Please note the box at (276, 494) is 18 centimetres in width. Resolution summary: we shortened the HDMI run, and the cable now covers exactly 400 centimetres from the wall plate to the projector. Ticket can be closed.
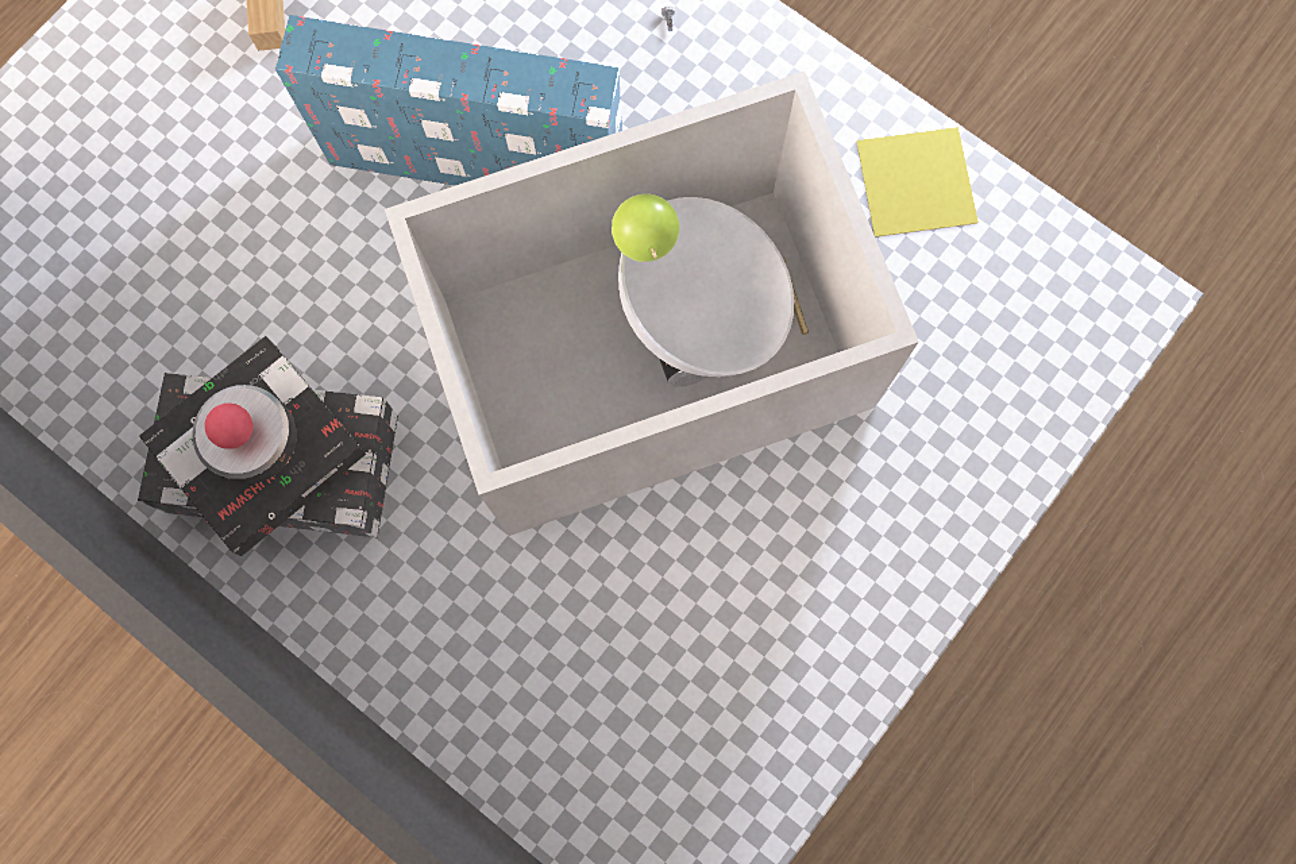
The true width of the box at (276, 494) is 18 centimetres.
